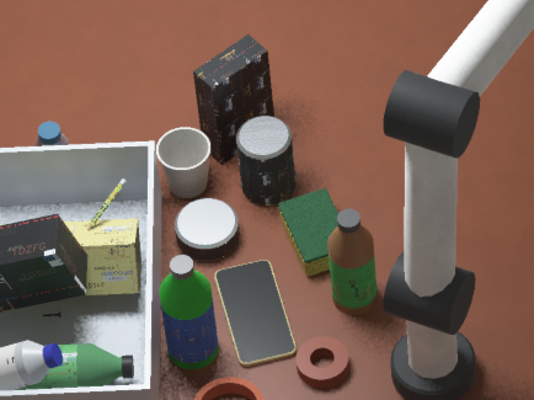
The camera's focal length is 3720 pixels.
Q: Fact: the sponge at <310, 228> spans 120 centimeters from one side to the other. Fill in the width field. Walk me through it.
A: 120 centimeters can't be right, so I'll go by the picture.
Depth ≈ 496.0 cm
Endpoints: (290, 240), (336, 225)
Size in the image = √((336 - 290)² + (240 - 225)²) = 48 px
Actual size = depth · size in the image / focal length = 496.0 · 48 / 3720 = 6.4 cm
